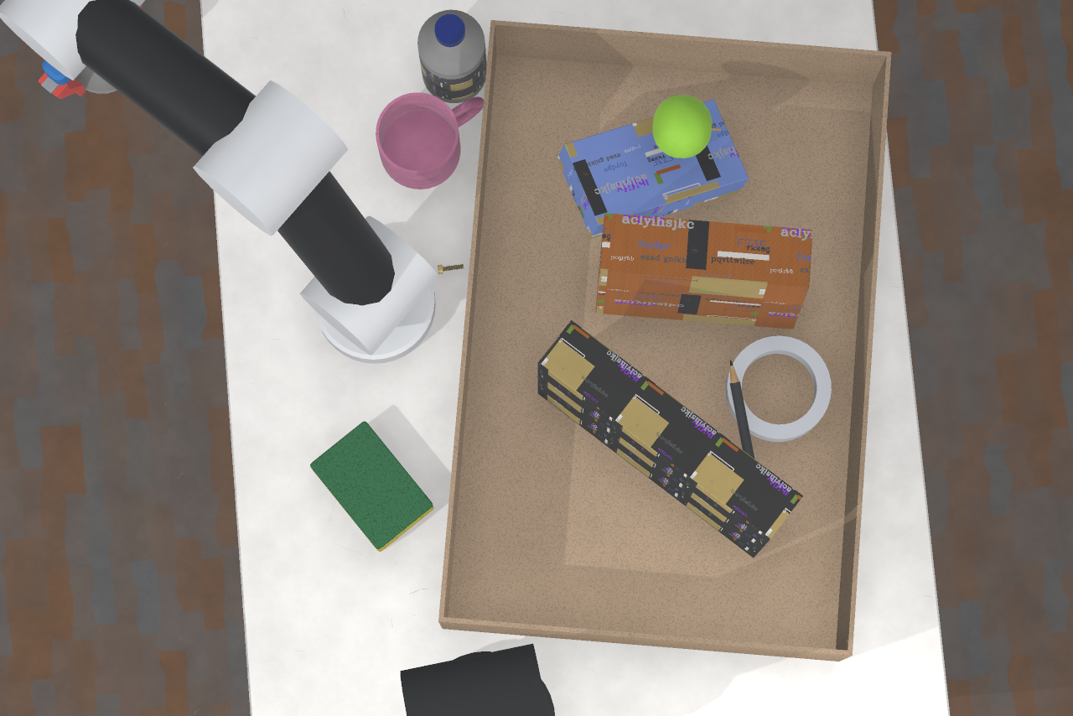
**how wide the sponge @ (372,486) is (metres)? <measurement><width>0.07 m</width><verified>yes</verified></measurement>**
0.07 m

